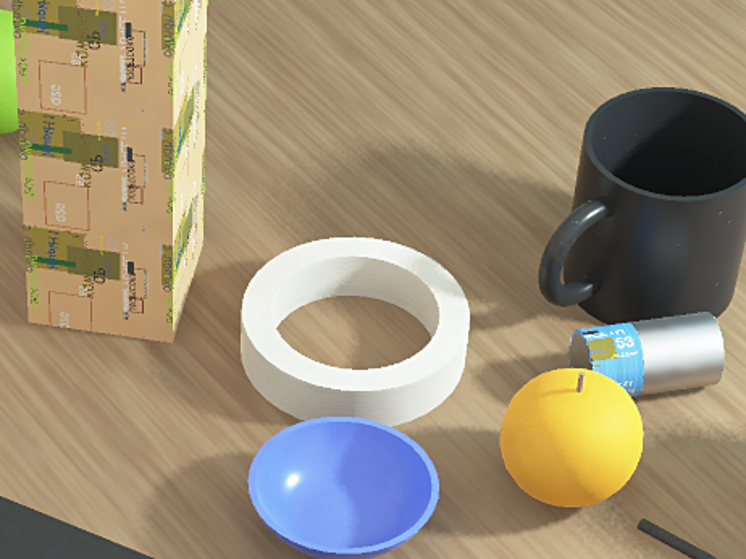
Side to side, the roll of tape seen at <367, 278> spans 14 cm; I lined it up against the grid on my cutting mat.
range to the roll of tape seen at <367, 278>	165.5 cm
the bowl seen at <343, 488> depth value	154.8 cm
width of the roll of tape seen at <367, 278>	14 cm
